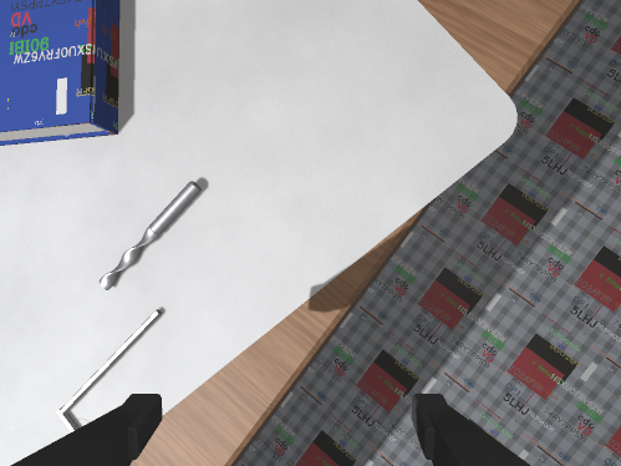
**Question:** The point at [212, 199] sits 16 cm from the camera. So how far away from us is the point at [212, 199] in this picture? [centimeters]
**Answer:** 16 centimeters

